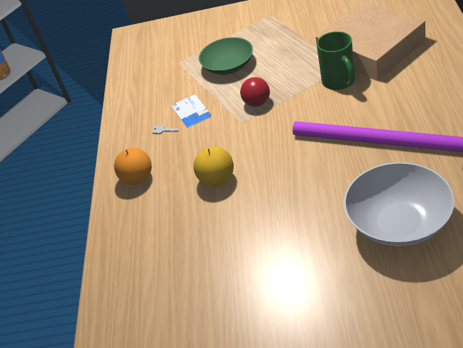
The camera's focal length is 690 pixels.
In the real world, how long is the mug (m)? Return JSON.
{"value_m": 0.11}
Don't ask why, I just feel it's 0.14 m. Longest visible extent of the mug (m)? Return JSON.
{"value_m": 0.11}
